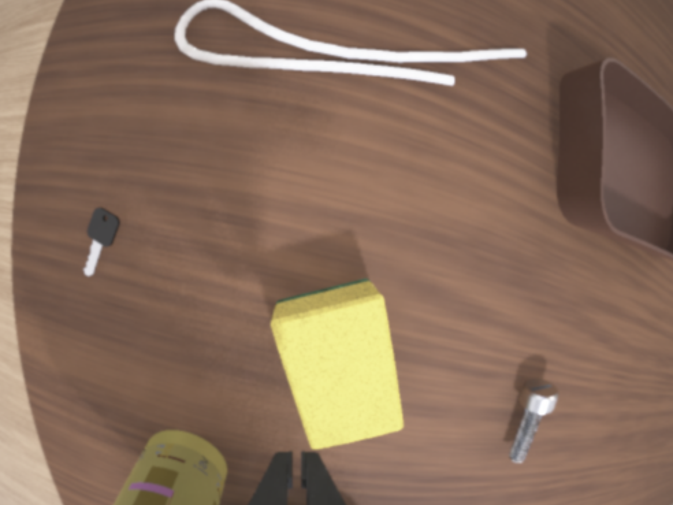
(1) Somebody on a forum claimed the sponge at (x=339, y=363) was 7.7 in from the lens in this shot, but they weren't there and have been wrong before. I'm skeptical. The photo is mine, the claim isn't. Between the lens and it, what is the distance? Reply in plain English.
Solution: About 6.2 in.
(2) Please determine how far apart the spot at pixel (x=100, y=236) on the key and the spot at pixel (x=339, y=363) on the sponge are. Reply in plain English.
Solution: 6.3 in
